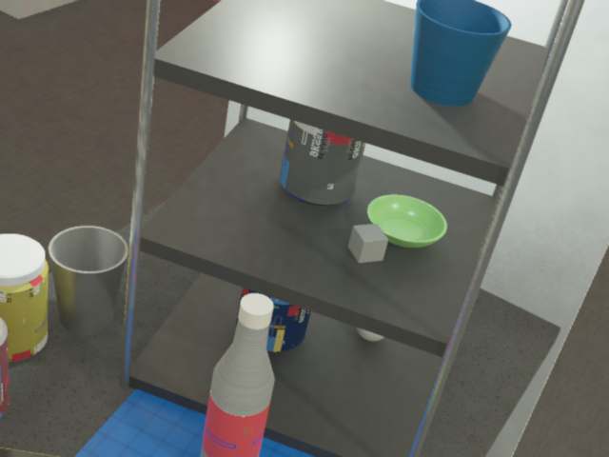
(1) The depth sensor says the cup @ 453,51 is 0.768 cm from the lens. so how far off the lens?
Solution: That 0.768 cm doesn't fit this picture. I'd estimate 0.768 m.
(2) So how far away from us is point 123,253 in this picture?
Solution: 1.059 m
